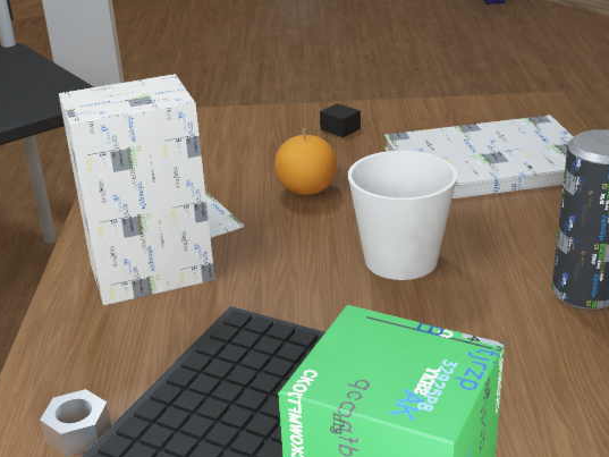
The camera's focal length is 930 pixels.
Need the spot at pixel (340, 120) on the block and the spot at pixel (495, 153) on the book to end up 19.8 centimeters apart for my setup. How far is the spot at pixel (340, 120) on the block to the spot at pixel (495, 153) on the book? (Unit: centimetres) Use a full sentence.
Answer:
The Euclidean distance from the spot at pixel (340, 120) on the block to the spot at pixel (495, 153) on the book measures 17.7 centimeters.
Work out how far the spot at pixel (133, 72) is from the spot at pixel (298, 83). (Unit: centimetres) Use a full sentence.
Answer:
Measured in 3D, the distance from the spot at pixel (133, 72) to the spot at pixel (298, 83) is 56.4 centimeters.
